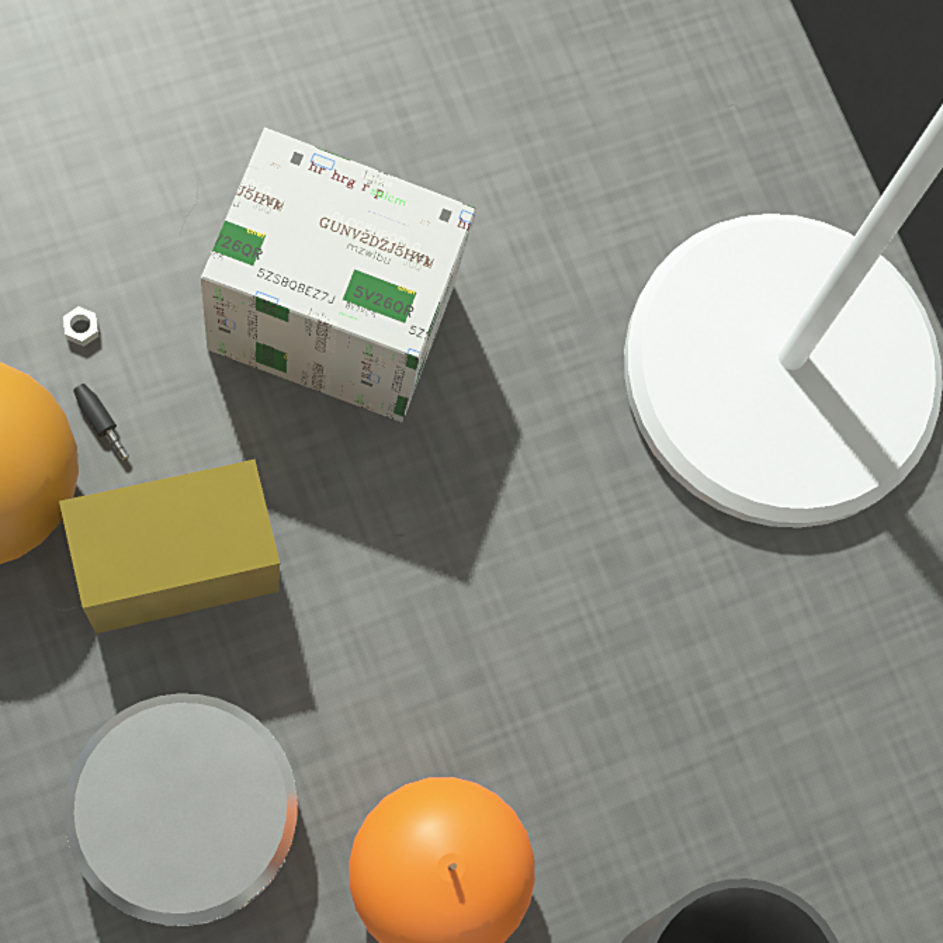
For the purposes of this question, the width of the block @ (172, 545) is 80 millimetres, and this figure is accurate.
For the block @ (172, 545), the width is 80 millimetres.
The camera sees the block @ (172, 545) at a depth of 707 millimetres.
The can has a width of 93 millimetres.
